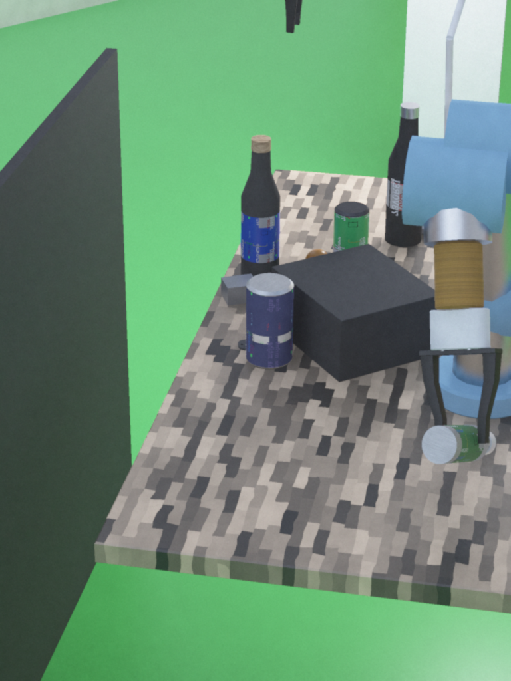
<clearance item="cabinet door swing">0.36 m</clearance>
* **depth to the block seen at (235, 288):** 2.48 m.
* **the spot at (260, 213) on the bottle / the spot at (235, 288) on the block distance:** 0.12 m.
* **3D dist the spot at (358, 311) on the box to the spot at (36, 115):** 3.13 m.
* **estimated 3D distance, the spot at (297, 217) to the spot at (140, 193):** 1.95 m.
